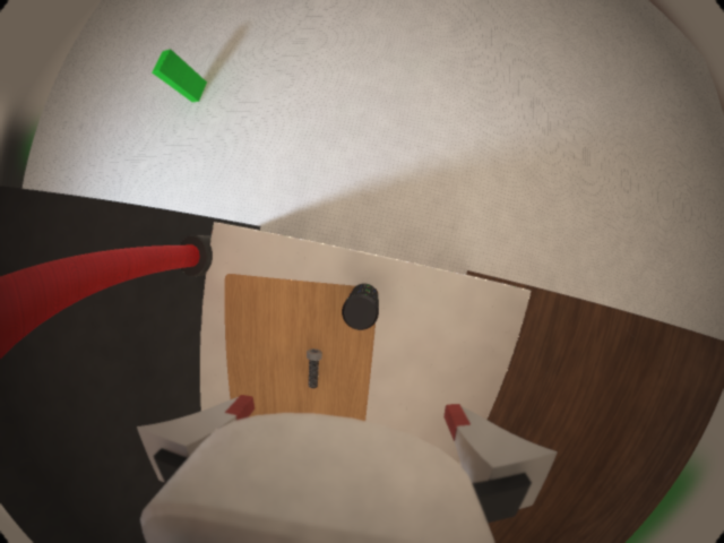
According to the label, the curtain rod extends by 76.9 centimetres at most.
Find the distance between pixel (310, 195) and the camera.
around 126.3 centimetres
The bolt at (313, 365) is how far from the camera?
around 51.1 centimetres
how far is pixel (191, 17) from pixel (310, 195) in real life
around 193.8 centimetres
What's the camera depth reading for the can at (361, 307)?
around 38.5 centimetres
